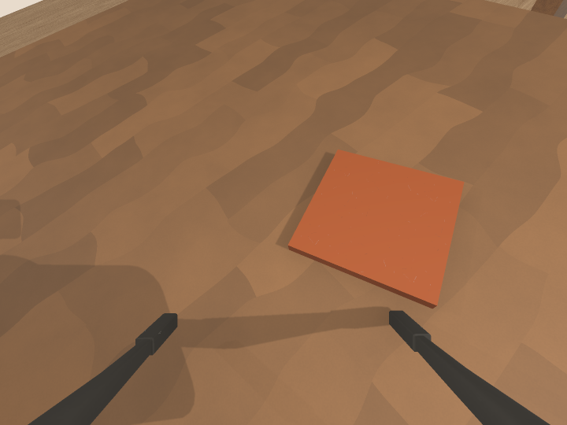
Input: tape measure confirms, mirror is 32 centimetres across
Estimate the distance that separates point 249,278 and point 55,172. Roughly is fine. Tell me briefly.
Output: Around 20 centimetres.
